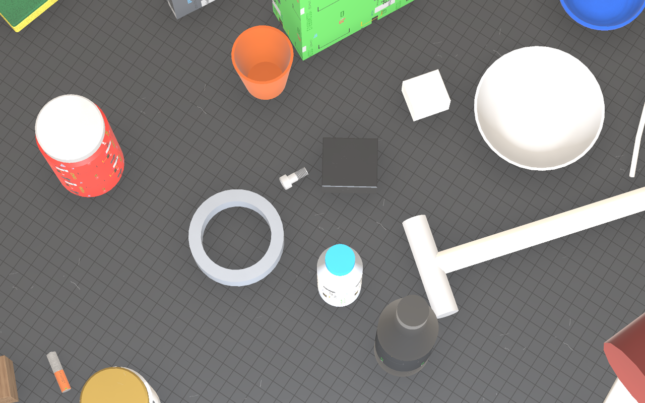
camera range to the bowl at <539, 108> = 1.7 m
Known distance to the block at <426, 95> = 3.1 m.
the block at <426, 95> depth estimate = 3.1 m
